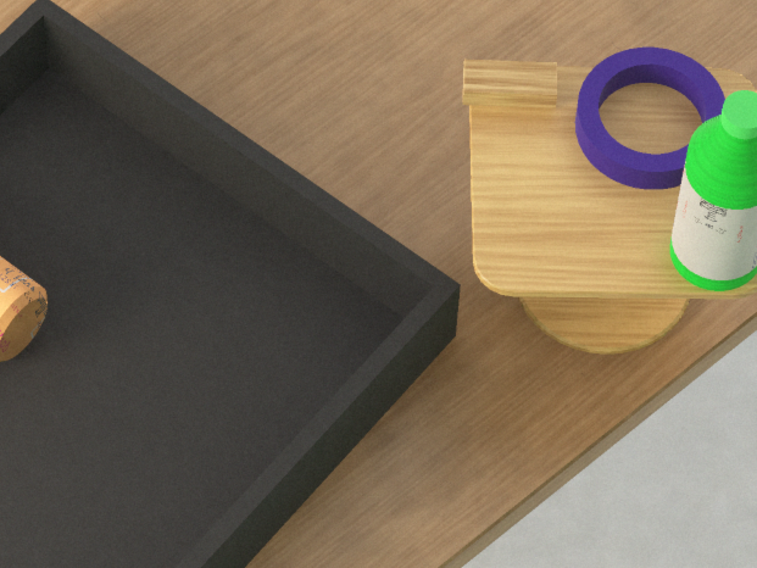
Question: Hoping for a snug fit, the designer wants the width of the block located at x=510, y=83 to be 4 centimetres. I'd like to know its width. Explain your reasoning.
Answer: Depth ~ 248.4 cm
Opposite edges: (509, 105), (510, 61)
Size in the image = sqrt((510 - 509)**2 + (105 - 61)**2) = 44 px
Focal length ~ 3480 px
Real size = depth * size in the image / focal length = 248.4 * 44 / 3480 = 3.1 cm
